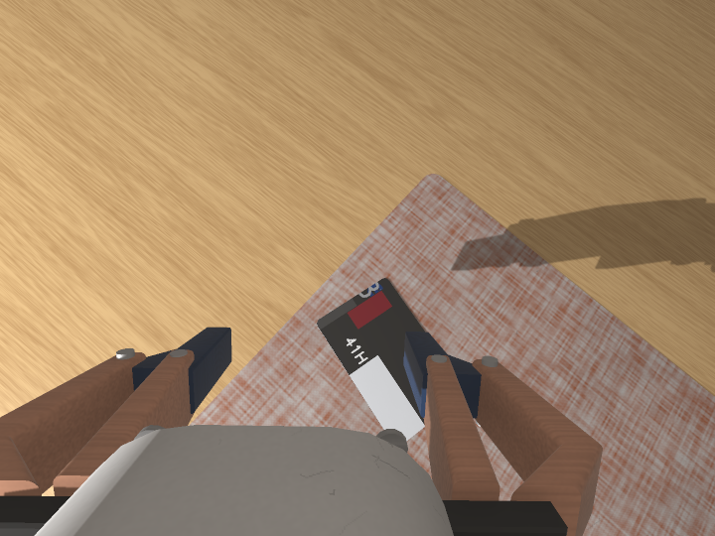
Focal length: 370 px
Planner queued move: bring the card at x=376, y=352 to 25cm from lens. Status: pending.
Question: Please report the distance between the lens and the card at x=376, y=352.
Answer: approx. 22.3cm

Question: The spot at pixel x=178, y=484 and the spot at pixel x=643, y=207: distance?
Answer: approx. 34.5cm

